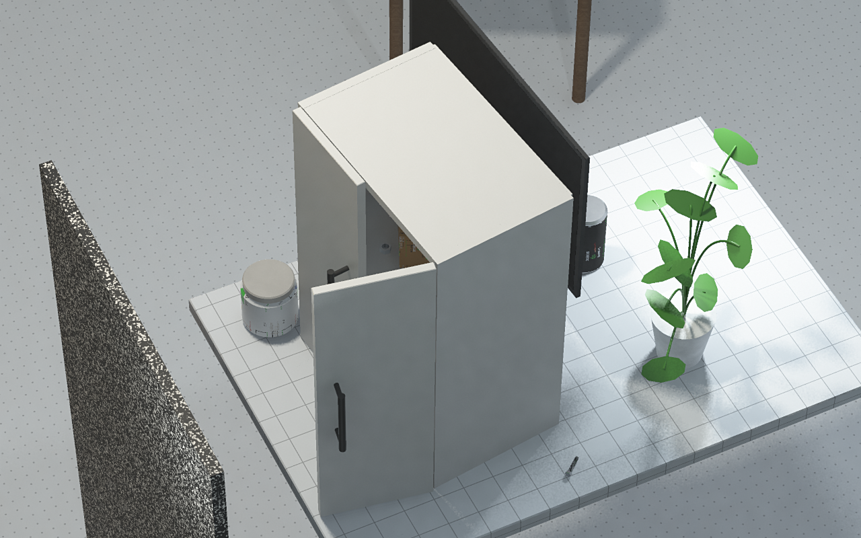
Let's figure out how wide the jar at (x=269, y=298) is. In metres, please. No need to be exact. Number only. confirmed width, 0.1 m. 0.1
